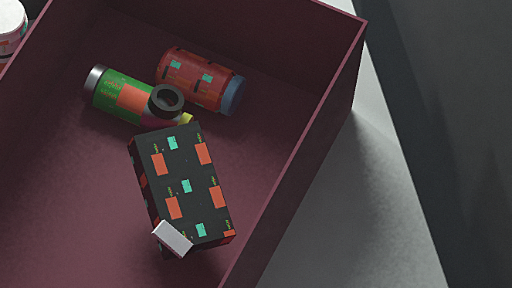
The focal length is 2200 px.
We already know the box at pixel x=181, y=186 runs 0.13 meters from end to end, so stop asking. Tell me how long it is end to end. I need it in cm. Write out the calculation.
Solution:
Physical size = 13.0 cm (from the question)
So the length is 13.0 cm.
